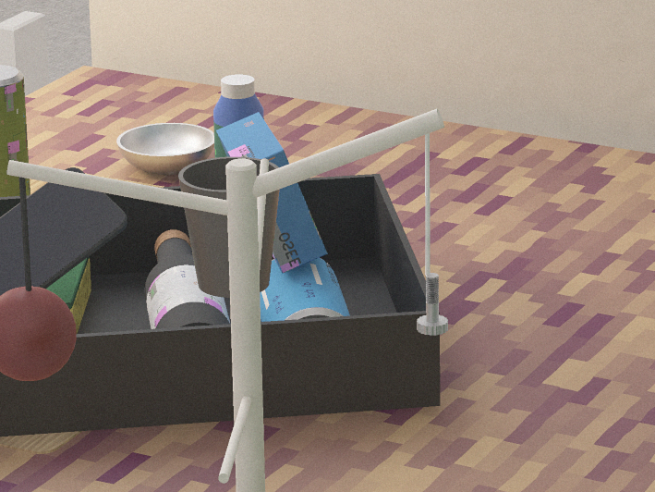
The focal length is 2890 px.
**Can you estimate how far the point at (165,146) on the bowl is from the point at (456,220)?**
approximately 0.32 m

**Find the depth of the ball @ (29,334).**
approximately 1.77 m

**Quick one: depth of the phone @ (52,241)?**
approximately 2.23 m

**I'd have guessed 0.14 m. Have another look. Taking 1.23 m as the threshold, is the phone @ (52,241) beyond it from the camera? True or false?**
true

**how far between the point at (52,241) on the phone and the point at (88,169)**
approximately 0.42 m

